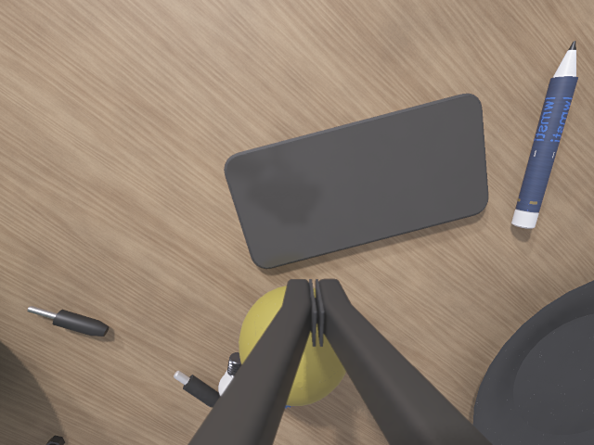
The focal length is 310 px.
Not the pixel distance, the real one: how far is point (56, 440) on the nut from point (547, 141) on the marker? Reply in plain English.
Roughly 15.4 inches.

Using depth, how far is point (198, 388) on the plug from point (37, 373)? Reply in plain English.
Estimated: 4.4 inches.

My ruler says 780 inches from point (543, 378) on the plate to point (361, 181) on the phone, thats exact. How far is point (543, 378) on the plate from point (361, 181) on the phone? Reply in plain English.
About 8.8 inches, going by the photo. Is 780 inches a typo?

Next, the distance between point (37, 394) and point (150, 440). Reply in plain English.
About 3.5 inches apart.

